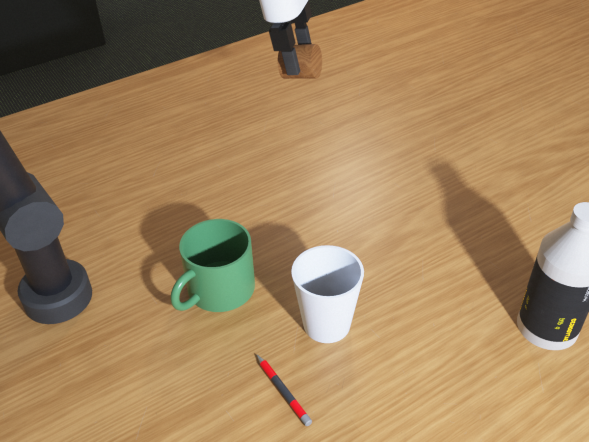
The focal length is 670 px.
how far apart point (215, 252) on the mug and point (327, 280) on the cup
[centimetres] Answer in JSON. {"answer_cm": 15.7}
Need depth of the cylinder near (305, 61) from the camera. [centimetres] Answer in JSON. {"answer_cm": 82.9}
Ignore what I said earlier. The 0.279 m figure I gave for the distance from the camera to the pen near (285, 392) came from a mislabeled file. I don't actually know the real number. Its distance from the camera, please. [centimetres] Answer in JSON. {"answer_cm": 70.9}
